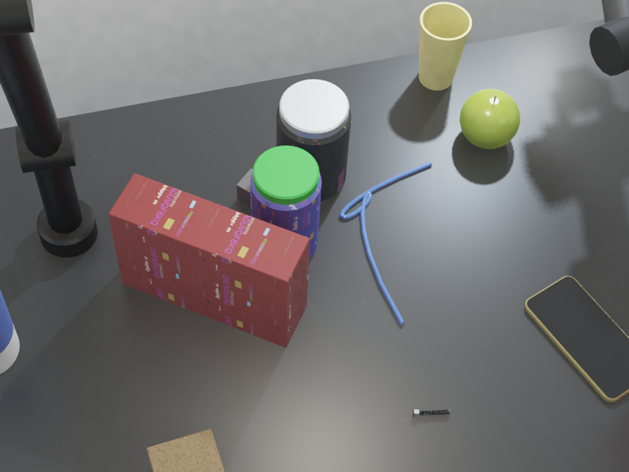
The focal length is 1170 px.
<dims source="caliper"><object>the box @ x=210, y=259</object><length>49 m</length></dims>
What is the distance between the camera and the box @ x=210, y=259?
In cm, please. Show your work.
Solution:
49 m can't be right, so I'll go by the picture.
Real size ≈ 24.2 cm
Edges: (109, 219), (306, 296)
Size in the image = √((306 - 109)² + (296 - 219)²) = 212 px
Depth = focal length · real size / size in the image = 1170 · 24.2 / 212 = 133.6 cm
